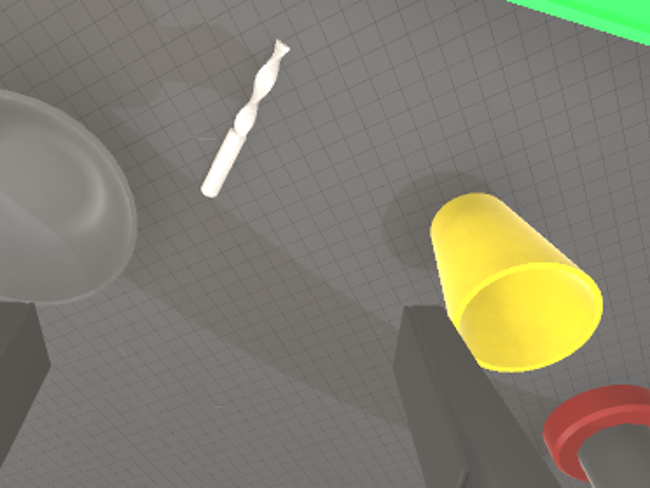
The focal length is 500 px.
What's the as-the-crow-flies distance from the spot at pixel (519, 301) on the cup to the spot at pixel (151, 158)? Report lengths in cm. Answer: about 21.6 cm
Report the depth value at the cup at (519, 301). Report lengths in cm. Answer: about 28.6 cm
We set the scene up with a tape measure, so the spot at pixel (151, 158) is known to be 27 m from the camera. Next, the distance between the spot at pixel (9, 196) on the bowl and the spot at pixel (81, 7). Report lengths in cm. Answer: about 11.9 cm
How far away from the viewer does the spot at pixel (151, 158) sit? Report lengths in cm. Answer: That 27 m doesn't fit this picture. I'd estimate 26.9 cm.
